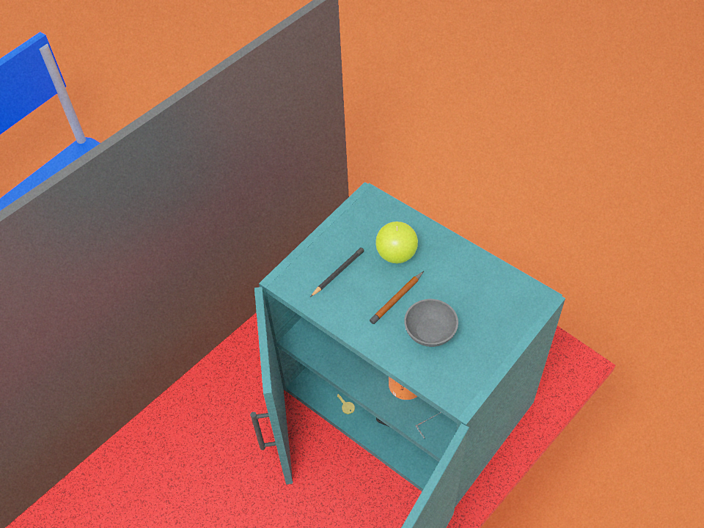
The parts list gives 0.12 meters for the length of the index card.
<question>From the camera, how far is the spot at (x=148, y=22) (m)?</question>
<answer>3.64</answer>
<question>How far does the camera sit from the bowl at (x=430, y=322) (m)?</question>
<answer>1.43</answer>
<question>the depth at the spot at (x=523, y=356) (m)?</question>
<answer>1.41</answer>
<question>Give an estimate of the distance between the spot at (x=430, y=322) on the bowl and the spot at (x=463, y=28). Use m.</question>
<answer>2.4</answer>
